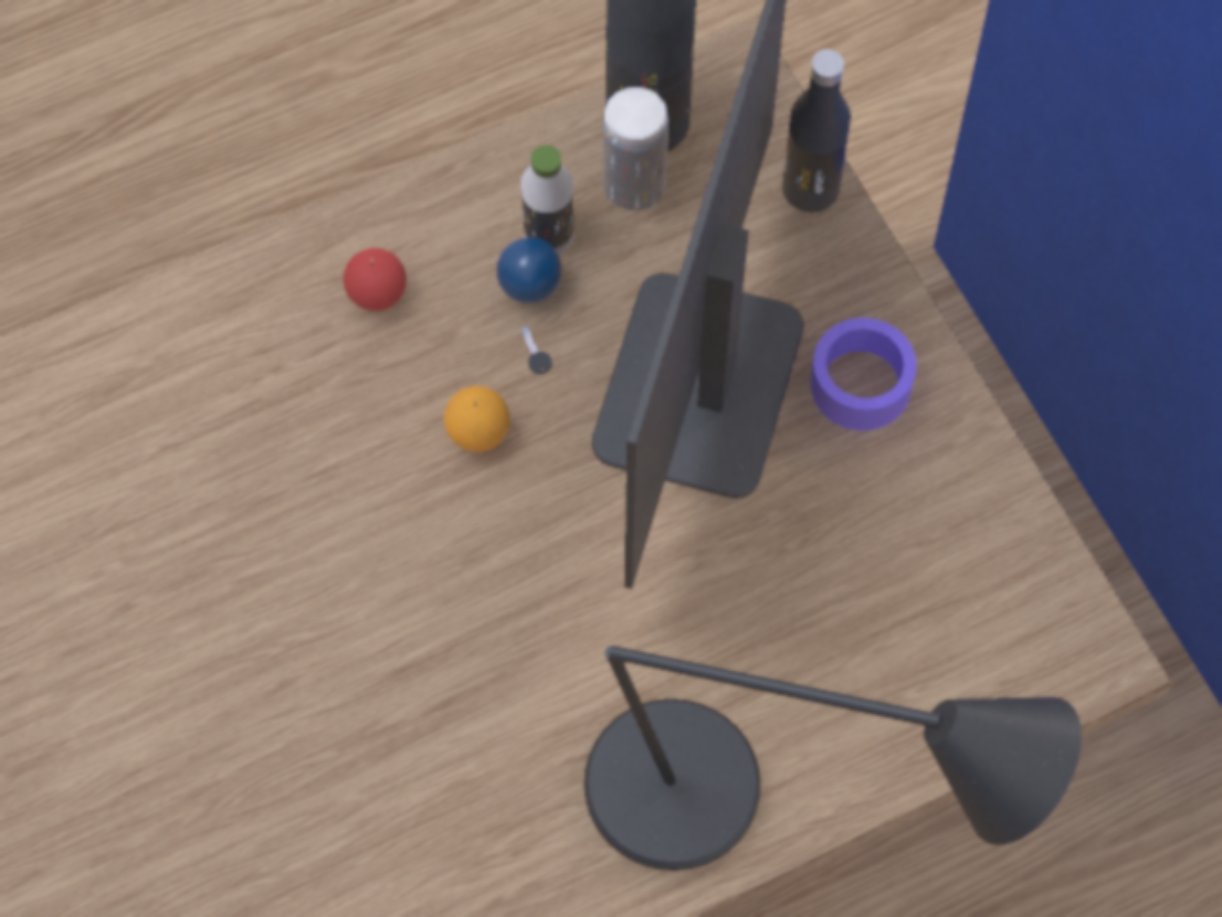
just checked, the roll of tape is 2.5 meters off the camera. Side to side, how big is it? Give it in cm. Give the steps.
Distance = 250.0 cm, as given
Opposite edges: (812, 374), (913, 374)
Apparent size = 913 - 812 = 101 px
Focal length: about 2700 px
Physical size = distance * apparent size / focal length = 250.0 * 101 / 2700 = 9.4 cm
